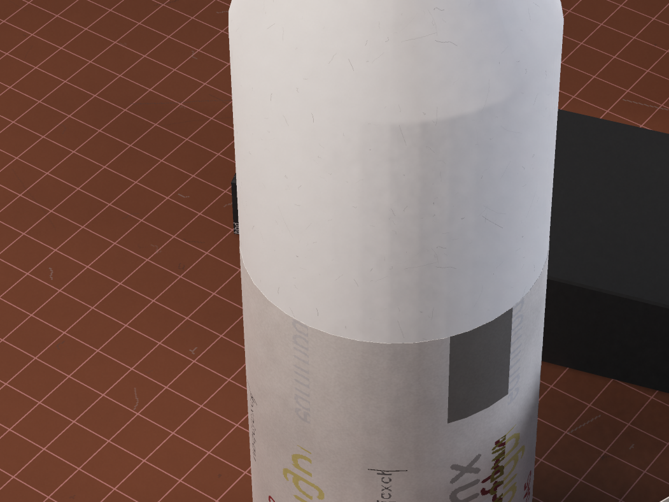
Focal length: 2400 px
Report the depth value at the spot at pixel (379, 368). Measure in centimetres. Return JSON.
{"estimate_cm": 65.7}
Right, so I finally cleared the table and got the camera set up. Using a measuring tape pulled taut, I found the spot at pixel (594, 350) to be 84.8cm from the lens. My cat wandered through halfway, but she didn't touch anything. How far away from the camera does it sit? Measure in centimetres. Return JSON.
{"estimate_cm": 84.8}
